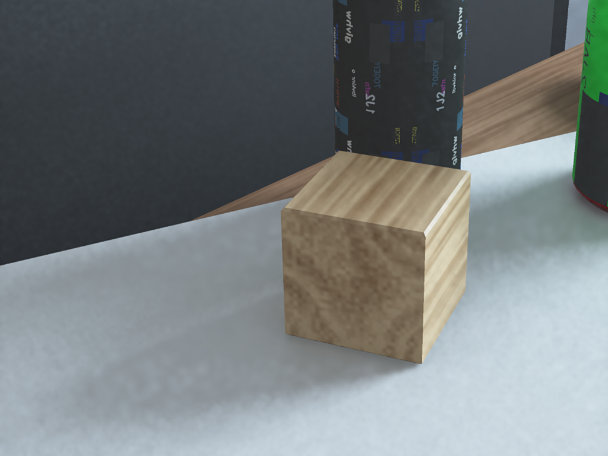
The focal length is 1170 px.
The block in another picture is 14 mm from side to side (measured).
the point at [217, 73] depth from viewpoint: 922 mm
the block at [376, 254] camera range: 371 mm
